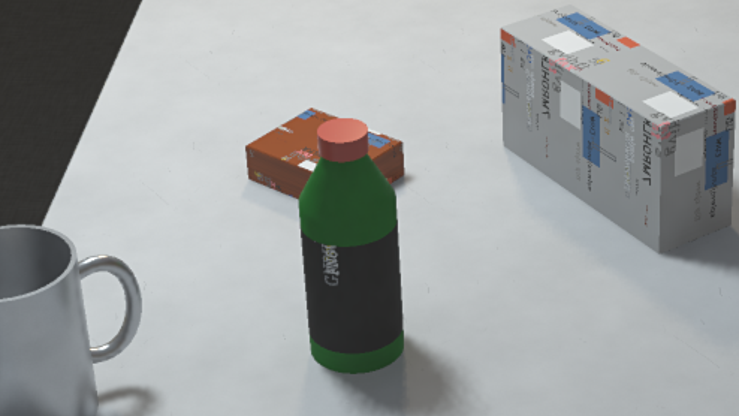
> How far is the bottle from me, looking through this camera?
1217 mm
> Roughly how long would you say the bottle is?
162 mm
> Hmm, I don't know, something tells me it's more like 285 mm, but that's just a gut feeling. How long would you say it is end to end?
162 mm
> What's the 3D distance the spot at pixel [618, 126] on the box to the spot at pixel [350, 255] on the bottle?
234 mm
